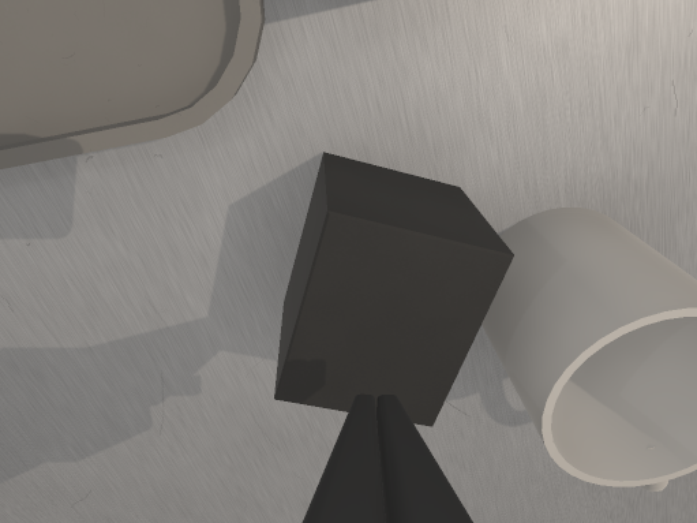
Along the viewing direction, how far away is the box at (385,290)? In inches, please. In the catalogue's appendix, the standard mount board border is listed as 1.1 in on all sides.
5.9

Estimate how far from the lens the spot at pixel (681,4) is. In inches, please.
7

